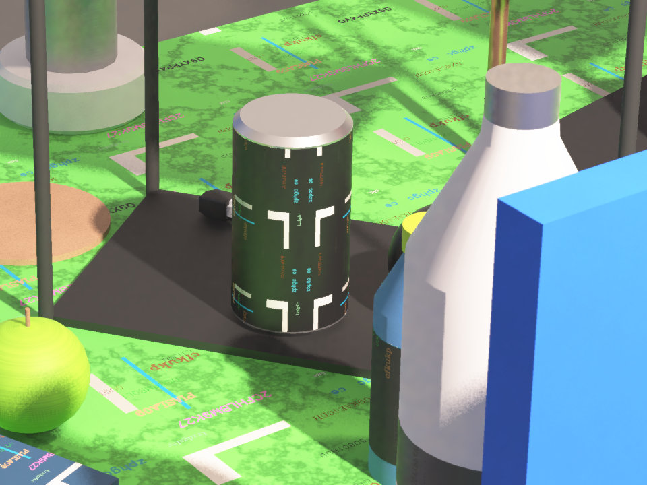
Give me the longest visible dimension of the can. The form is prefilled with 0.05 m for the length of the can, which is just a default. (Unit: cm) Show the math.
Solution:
Depth ≈ 148.8 cm
Endpoints: (291, 335), (292, 94)
Size in the image = √((292 - 291)² + (335 - 94)²) = 241 px
Focal length ≈ 2690 px
True size = depth × size in the image / focal length = 148.8 × 241 / 2690 = 13.3 cm
